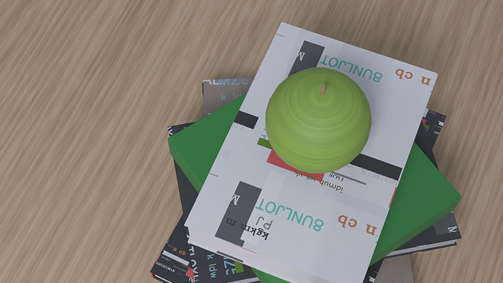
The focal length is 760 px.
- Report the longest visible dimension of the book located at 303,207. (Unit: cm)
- 19 centimeters.
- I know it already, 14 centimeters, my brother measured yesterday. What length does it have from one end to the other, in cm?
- 14 centimeters.
